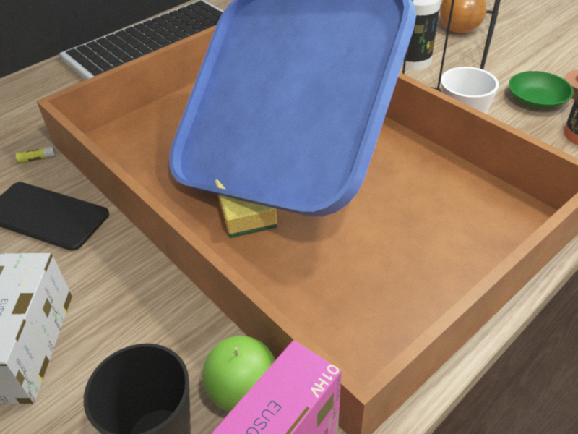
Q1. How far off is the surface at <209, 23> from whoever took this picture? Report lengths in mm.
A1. 1055mm

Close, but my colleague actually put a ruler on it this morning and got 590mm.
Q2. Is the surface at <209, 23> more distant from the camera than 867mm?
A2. No

